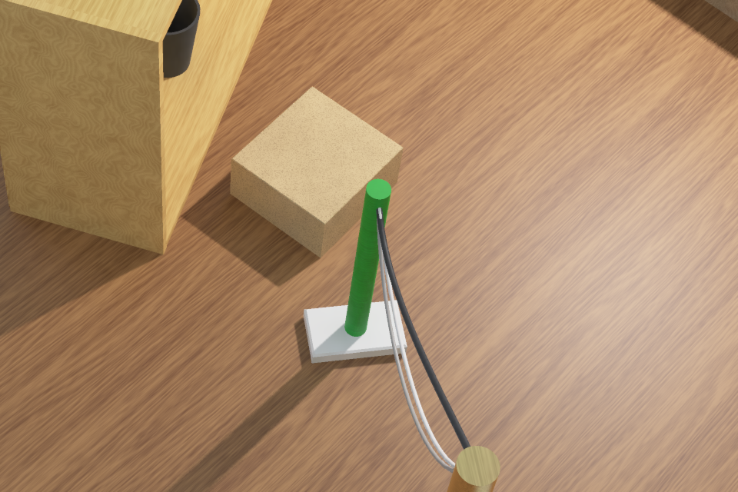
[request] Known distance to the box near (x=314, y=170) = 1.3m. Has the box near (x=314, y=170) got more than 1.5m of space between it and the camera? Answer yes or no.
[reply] No.
